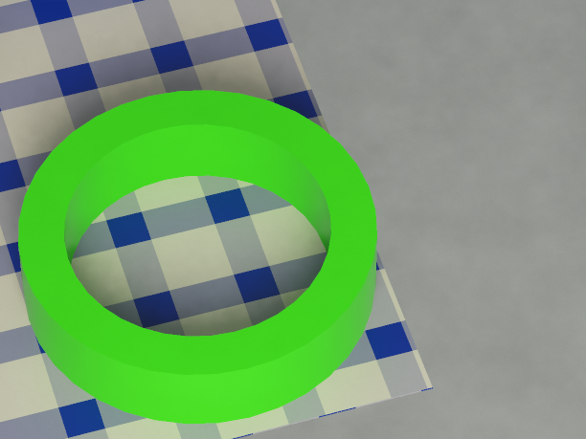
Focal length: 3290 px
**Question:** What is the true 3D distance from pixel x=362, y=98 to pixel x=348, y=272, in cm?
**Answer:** It's about 126.4 cm.

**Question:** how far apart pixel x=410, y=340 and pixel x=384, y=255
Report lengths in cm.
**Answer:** I'd say 116.6 cm.

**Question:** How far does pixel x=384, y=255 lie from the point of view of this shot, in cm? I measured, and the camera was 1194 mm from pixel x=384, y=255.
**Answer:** Using the given value, 119.4 cm.

